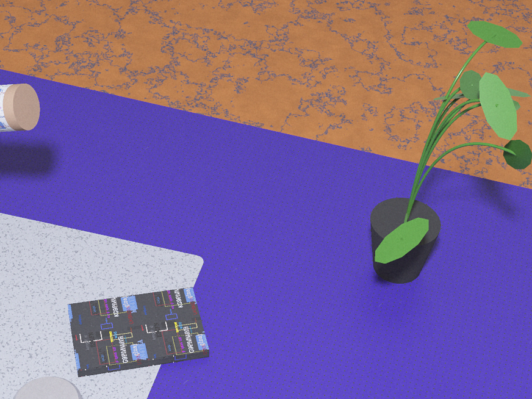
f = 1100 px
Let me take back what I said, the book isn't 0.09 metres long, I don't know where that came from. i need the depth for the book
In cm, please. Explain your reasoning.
Actual size ≈ 17.3 cm
Edge pixels: (72, 340), (201, 321)
Size in the image = √((201 - 72)² + (340 - 321)²) = 130 px
Distance = focal length · actual size / size in the image = 1100 · 17.3 / 130 = 146.4 cm
